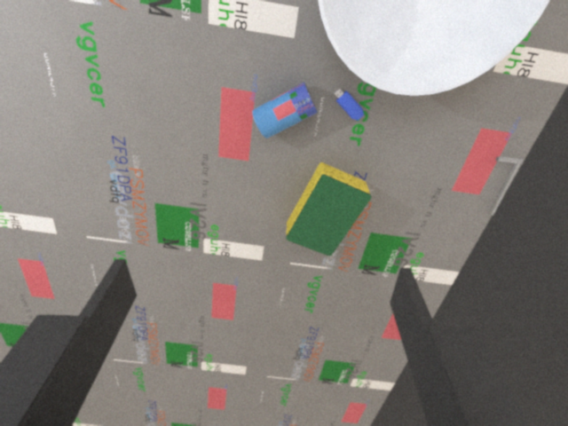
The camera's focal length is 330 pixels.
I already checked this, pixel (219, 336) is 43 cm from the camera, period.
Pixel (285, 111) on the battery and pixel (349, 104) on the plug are 5 cm apart.
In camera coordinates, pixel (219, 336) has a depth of 43 cm.
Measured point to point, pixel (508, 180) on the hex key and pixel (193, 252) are 31 cm apart.
